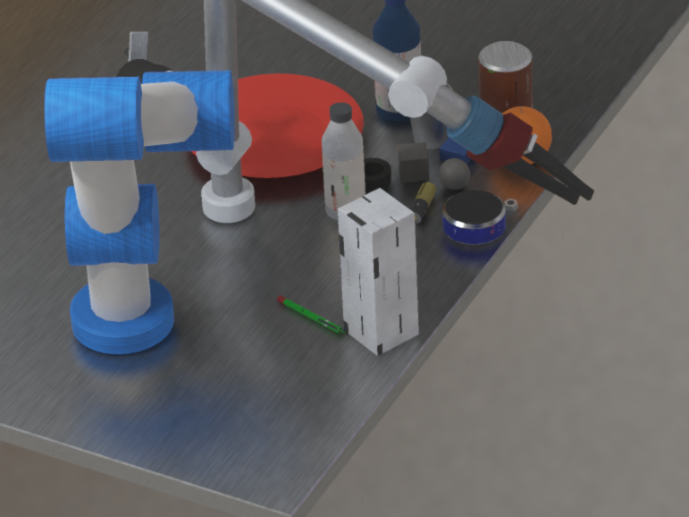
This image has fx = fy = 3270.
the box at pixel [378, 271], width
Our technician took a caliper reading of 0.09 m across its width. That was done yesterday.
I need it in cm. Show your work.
Real span ≈ 9.0 cm, as given
There's nothing to calculate: the width is 9.0 cm.
